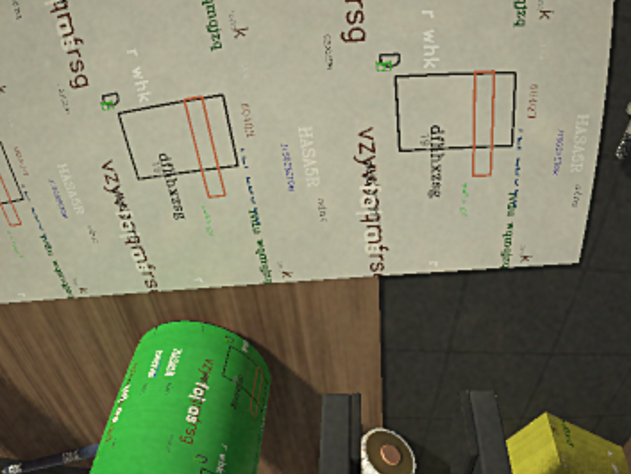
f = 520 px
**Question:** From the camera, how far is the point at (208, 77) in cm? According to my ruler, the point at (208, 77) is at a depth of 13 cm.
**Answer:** 13cm

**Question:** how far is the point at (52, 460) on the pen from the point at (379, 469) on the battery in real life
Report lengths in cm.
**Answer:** 17.8cm

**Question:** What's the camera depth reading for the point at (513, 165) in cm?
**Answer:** 13.7cm

